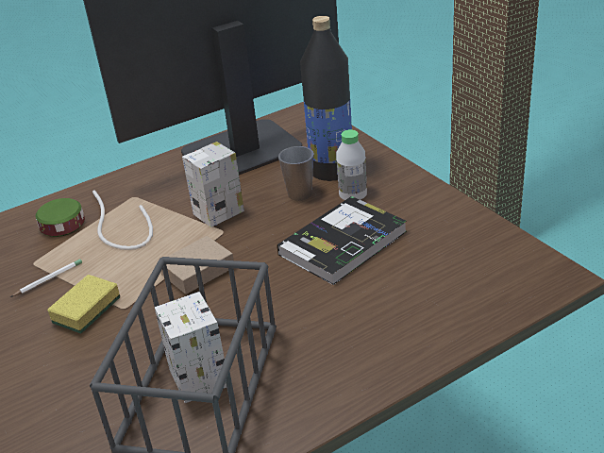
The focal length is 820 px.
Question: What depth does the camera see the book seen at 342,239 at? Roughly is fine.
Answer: 139 centimeters

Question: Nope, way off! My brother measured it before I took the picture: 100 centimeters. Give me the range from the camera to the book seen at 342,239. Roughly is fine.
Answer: 100 centimeters

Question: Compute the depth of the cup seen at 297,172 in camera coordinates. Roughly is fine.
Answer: 108 centimeters

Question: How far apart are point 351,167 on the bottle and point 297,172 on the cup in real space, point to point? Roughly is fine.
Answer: 7 centimeters

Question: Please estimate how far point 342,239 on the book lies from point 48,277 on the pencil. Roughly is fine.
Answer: 36 centimeters

